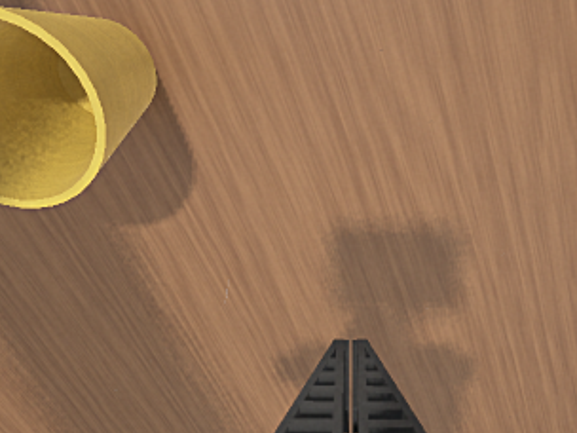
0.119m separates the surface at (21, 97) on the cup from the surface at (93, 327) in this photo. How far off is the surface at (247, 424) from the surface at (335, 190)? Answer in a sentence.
The straight-line distance between the surface at (335, 190) and the surface at (247, 424) is 0.144m.
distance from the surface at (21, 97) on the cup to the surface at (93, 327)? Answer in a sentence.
The 3D distance between the surface at (21, 97) on the cup and the surface at (93, 327) comes to 0.119m.
